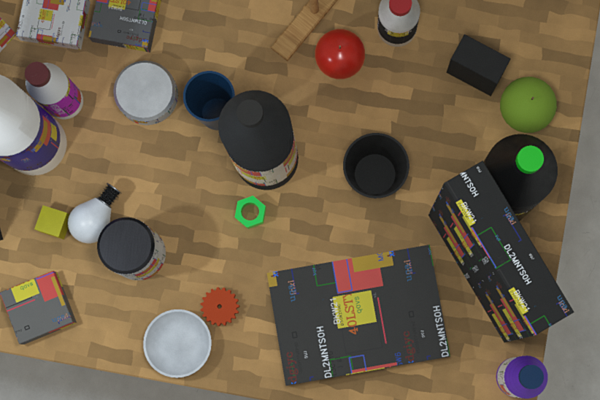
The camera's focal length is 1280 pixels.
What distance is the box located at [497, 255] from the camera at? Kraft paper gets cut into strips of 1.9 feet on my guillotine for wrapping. 4.8 feet
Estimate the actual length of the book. 0.7 feet
